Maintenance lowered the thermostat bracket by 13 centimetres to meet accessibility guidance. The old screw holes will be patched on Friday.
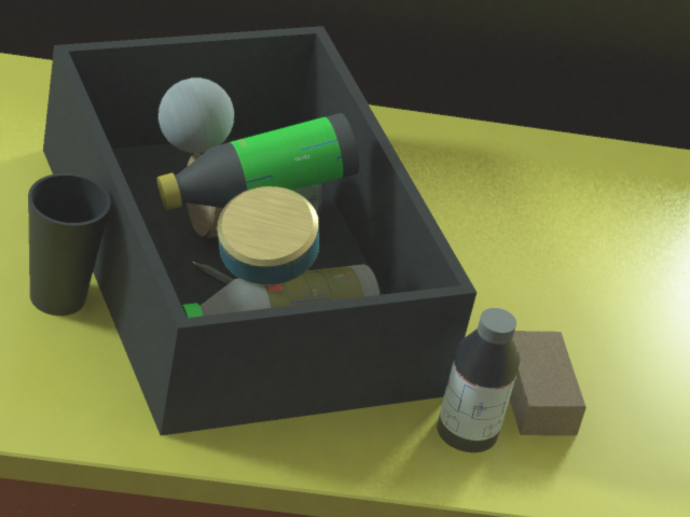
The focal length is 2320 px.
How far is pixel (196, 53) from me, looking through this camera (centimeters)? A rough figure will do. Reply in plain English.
The distance between the lens and pixel (196, 53) is 213 centimetres.
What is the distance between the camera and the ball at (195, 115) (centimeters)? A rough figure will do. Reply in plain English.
The z-distance from the camera to the ball at (195, 115) is 203 centimetres.
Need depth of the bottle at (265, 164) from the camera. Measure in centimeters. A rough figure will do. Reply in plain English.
Along the camera's viewing axis, the bottle at (265, 164) is 199 centimetres out.
